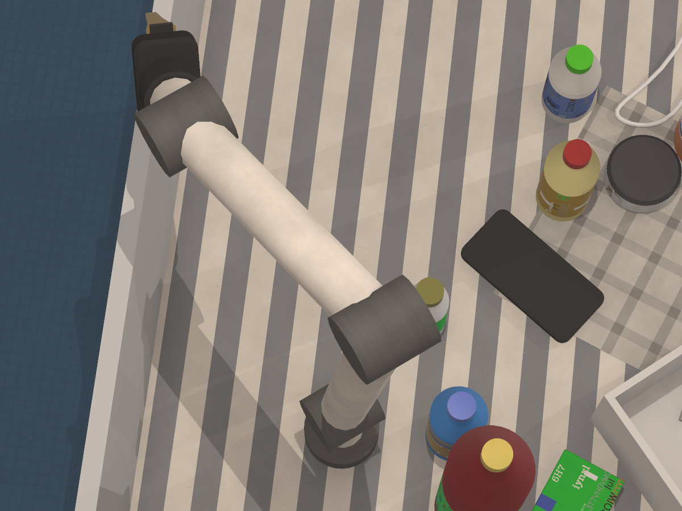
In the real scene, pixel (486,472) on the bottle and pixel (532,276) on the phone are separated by 40 centimetres, point to point.
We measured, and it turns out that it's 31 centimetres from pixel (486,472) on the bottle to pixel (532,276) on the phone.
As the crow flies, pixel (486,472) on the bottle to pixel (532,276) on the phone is 31 centimetres.
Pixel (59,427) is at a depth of 226 centimetres.
